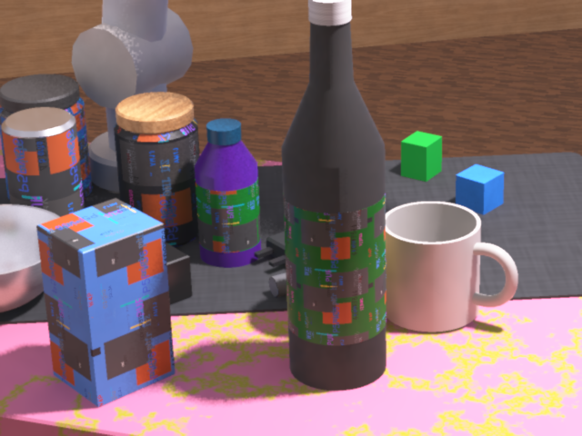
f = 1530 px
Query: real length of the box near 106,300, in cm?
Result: 14.8 centimetres.
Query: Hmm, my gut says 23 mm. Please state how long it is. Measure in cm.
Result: 14.8 centimetres.
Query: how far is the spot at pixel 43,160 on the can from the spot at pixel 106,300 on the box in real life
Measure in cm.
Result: 25.5 centimetres.
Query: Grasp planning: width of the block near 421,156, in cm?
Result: 4.1 centimetres.
